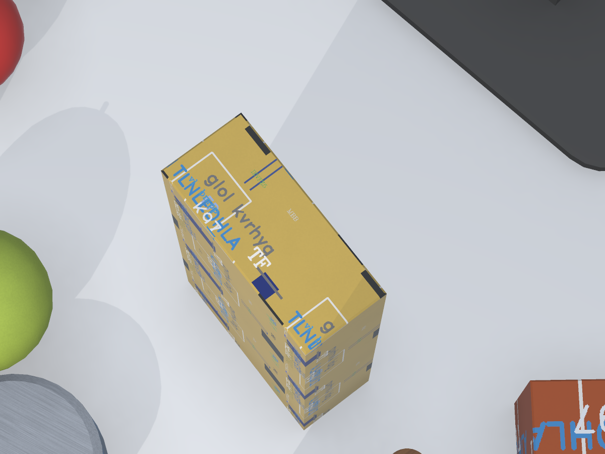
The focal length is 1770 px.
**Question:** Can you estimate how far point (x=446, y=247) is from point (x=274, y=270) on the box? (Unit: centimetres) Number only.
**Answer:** 20.9

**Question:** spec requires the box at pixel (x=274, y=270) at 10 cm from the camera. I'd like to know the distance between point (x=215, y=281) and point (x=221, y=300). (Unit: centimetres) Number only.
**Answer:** 3.1

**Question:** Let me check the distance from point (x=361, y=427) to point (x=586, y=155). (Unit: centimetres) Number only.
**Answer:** 17.4

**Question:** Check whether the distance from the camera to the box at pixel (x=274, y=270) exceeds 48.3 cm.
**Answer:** Yep.

